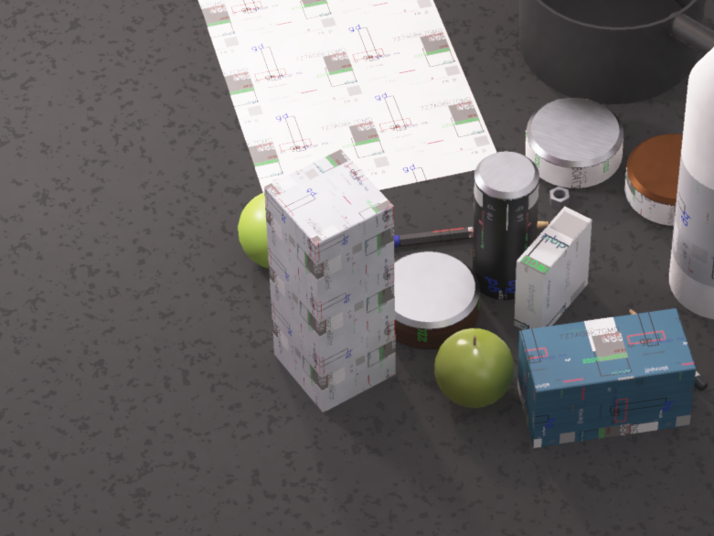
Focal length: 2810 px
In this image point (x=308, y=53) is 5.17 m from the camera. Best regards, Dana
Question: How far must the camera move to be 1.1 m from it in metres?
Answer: 4.07

